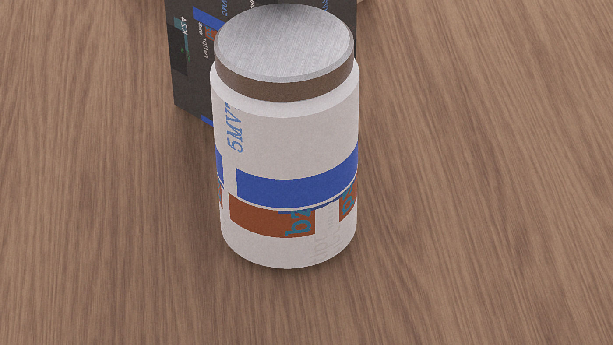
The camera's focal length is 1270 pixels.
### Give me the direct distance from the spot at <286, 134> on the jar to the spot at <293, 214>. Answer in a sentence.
The spot at <286, 134> on the jar and the spot at <293, 214> are 5 cm apart.

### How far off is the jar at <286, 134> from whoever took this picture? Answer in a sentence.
The jar at <286, 134> has a depth from the camera of 59.9 cm.

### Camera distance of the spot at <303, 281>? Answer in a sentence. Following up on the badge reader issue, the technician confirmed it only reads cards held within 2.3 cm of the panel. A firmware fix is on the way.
Along the camera's viewing axis, the spot at <303, 281> is 65.6 cm out.

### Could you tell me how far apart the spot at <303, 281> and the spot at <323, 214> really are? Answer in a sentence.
Between the spot at <303, 281> and the spot at <323, 214>, the distance is 4.1 cm.

